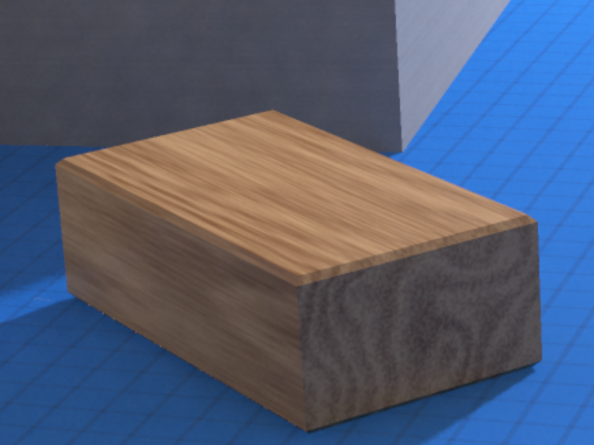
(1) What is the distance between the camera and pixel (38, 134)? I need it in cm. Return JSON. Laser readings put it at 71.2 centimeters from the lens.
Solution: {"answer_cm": 71.2}
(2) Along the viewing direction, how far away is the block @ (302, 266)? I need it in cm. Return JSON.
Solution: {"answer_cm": 51.5}
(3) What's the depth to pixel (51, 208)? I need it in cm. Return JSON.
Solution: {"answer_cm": 66.3}
